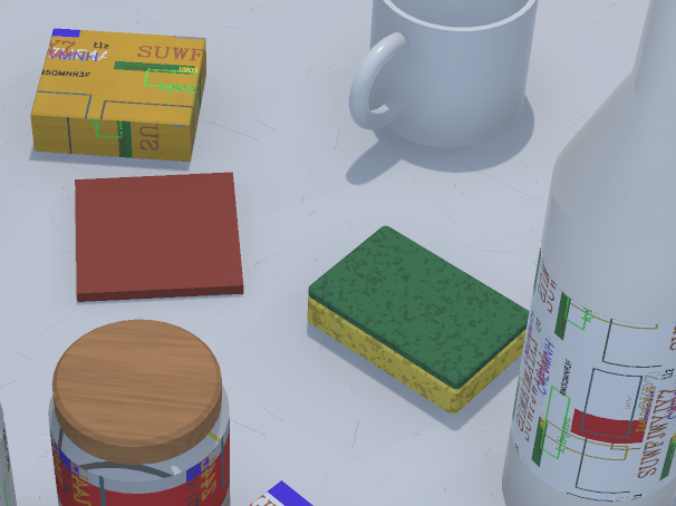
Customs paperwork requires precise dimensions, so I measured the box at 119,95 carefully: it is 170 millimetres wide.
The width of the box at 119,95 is 170 millimetres.
